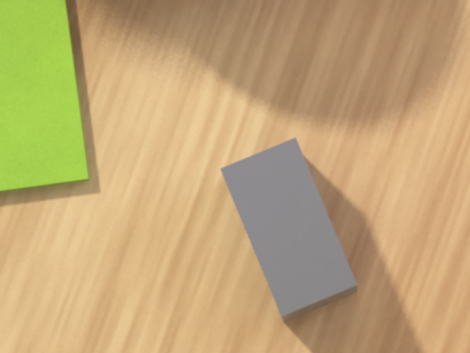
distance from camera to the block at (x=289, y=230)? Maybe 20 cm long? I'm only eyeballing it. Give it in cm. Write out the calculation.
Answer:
True span ≈ 4.3 cm
Edges: (258, 153), (321, 306)
Span in the image = √((321 − 258)² + (306 − 153)²) = 165 px
Focal length ≈ 2640 px
Distance from the camera = focal length × true span ÷ span in the image = 2640 × 4.3 ÷ 165 = 68.8 cm
